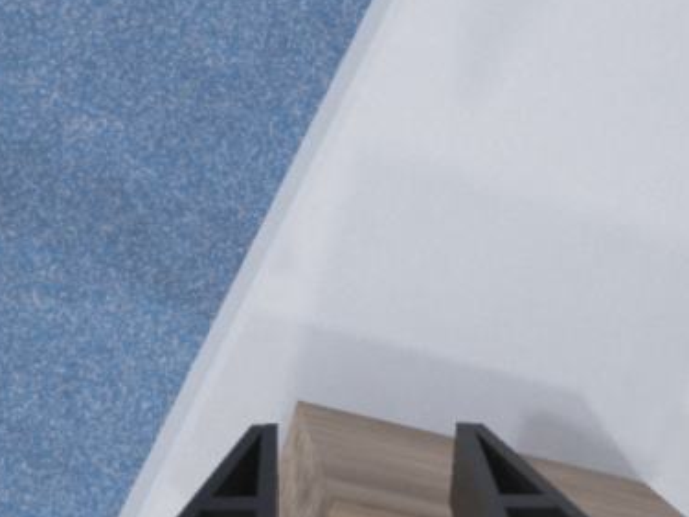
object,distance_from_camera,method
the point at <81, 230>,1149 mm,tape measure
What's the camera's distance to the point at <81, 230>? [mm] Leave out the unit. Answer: 1149
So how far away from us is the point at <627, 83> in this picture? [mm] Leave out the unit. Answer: 190
